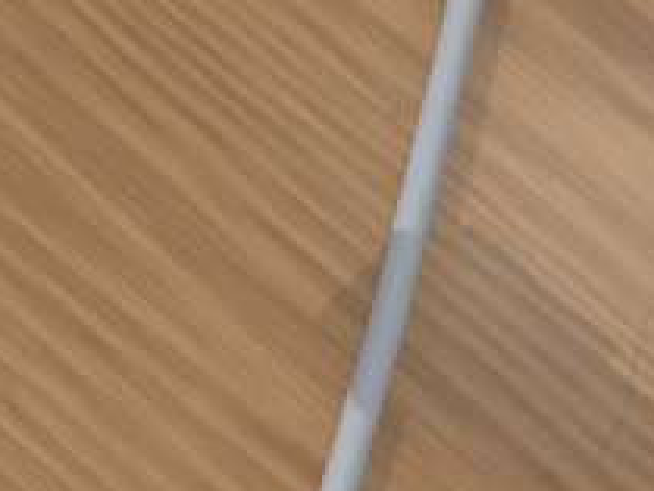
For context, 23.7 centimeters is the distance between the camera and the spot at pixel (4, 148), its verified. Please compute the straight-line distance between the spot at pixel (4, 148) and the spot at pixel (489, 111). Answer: 7.6 centimeters
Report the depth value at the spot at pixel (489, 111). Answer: 23.6 centimeters
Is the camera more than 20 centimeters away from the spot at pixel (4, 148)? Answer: yes
